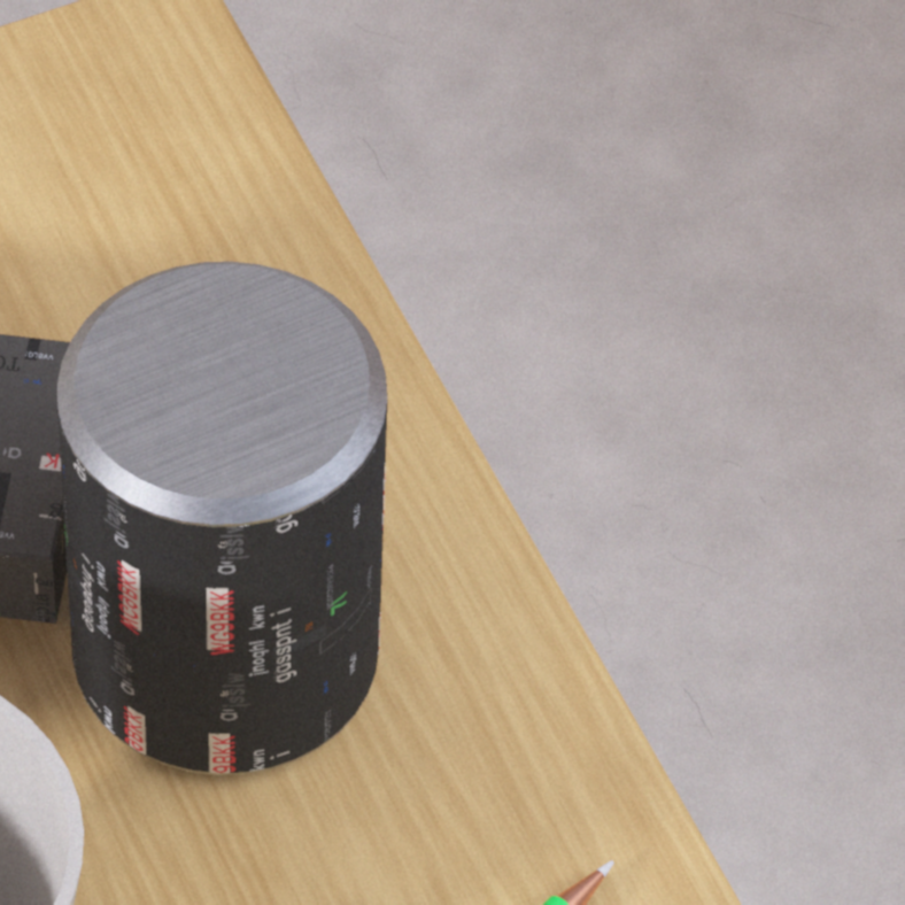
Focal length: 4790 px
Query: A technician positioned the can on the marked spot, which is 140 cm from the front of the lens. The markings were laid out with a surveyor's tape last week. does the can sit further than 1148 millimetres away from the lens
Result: yep
